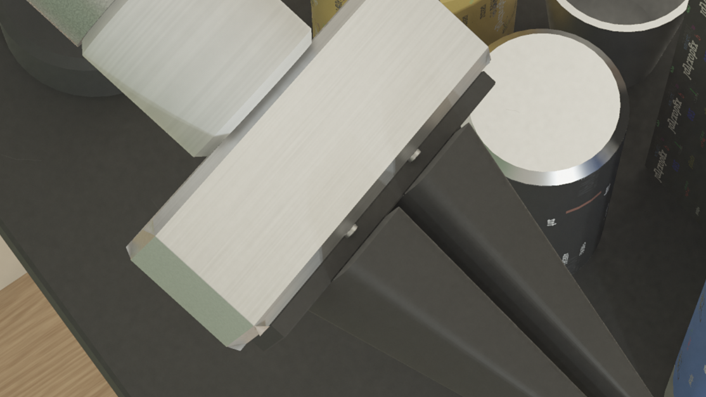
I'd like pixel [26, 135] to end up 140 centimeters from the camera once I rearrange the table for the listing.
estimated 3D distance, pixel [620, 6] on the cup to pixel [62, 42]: 25 centimeters
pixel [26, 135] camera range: 103 centimeters
